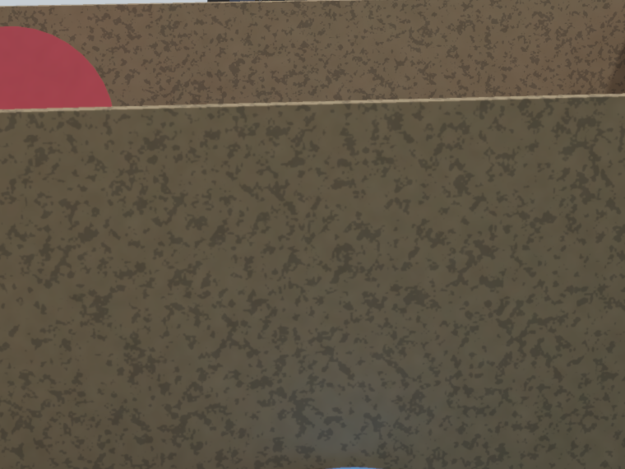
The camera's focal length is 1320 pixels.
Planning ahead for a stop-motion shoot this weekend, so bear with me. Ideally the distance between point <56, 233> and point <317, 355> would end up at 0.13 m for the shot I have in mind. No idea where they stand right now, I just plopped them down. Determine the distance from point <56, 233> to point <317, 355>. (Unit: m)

0.082 m.

